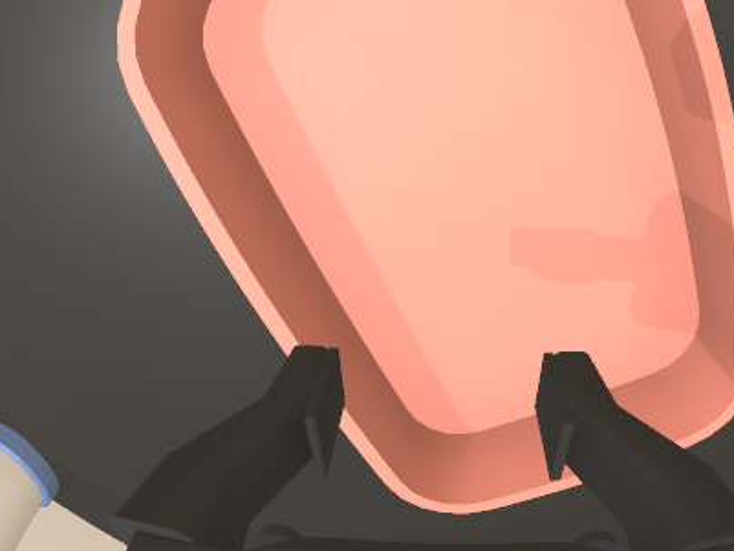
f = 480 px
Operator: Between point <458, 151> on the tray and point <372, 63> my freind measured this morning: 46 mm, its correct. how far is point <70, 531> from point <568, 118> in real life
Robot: About 576 mm.
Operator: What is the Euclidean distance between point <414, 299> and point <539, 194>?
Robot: About 69 mm.
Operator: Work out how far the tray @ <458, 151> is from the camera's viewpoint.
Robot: About 173 mm.
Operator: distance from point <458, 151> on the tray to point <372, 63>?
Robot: 46 mm.
